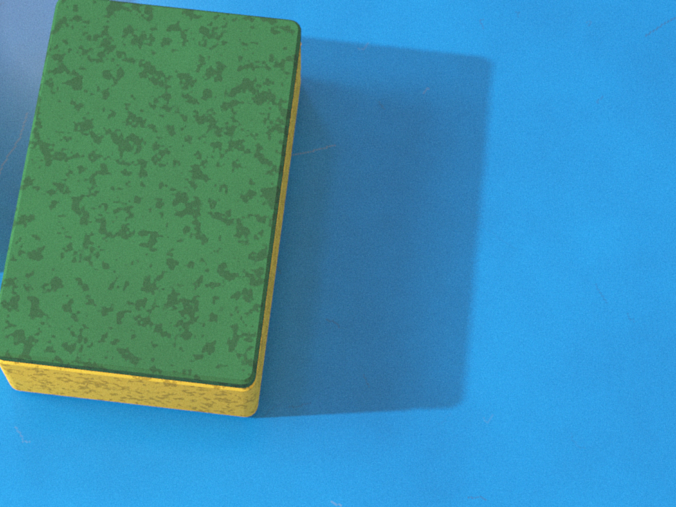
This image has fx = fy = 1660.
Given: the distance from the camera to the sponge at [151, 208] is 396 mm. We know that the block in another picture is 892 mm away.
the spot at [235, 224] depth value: 395 mm
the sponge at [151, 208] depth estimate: 396 mm
